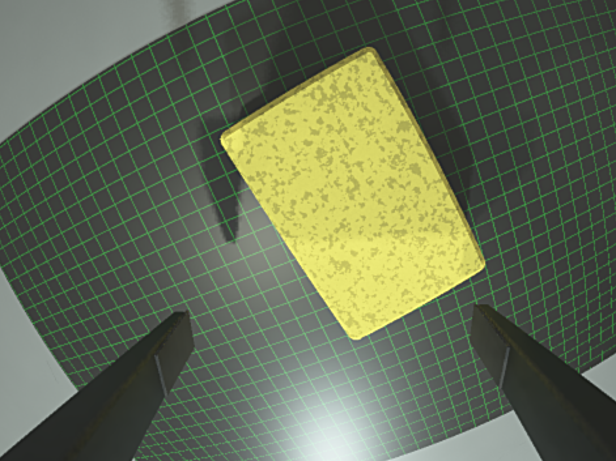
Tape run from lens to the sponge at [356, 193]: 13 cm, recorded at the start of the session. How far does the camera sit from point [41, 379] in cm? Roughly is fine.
19 cm
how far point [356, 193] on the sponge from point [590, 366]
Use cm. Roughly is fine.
18 cm
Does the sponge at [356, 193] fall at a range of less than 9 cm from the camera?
Nope
